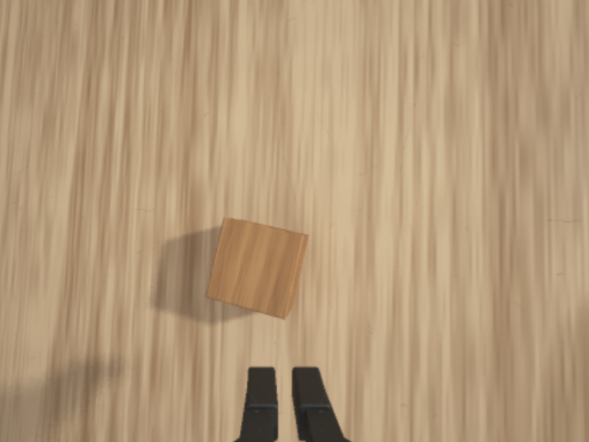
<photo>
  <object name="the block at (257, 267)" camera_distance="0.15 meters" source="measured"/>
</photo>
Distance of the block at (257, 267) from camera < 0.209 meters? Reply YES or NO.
YES.
